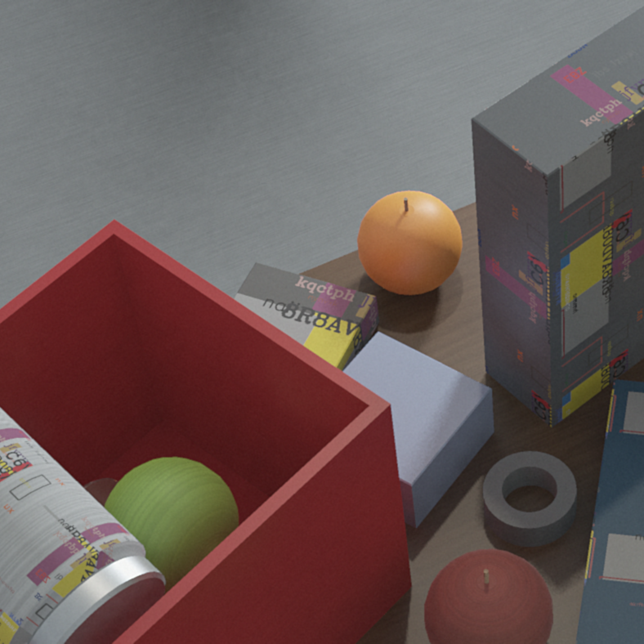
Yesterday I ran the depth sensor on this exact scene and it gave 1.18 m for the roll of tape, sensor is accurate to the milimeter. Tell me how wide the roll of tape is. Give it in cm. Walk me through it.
Depth ≈ 118.0 cm (as stated)
Edge pixels: (483, 498), (575, 498)
Size in pixels = 575 − 483 = 92 px
Focal length ≈ 2060 px
Actual size = depth × size in pixels ÷ focal length = 118.0 × 92 ÷ 2060 = 5.3 cm
